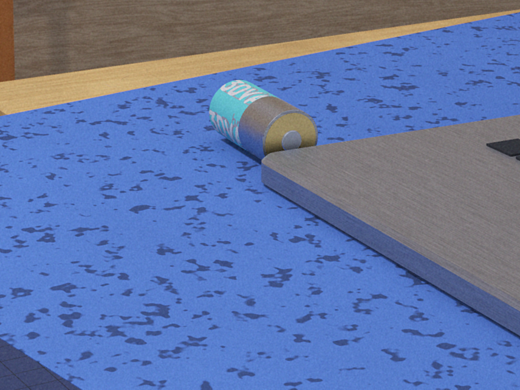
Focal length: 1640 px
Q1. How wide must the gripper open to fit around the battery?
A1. 2.6 centimeters wide.

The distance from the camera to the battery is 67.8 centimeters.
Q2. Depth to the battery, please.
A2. Depth: 67.8 centimeters.

